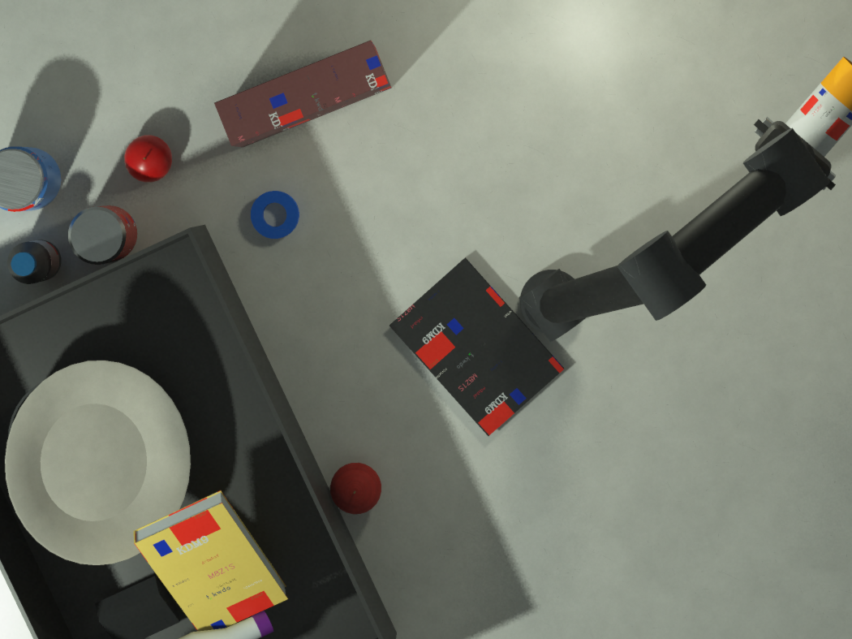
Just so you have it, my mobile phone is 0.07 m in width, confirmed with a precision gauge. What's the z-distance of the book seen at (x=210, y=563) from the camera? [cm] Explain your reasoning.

Physical size ~ 13.0 cm
Edges: (170, 592), (252, 536)
Size in the image = sqrt((252 - 170)**2 + (592 - 536)**2) = 99 px
Focal length ~ 2270 px
Distance = focal length * physical size / size in the image = 2270 * 13.0 / 99 = 298.1 cm
